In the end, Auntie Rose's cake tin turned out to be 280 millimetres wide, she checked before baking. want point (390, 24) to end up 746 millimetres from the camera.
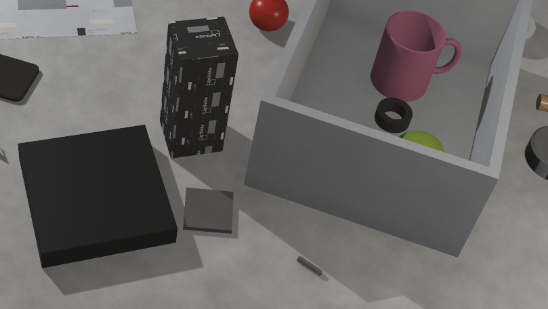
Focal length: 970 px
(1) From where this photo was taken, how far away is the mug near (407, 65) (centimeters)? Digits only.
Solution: 138.5
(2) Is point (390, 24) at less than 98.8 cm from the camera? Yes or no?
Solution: No
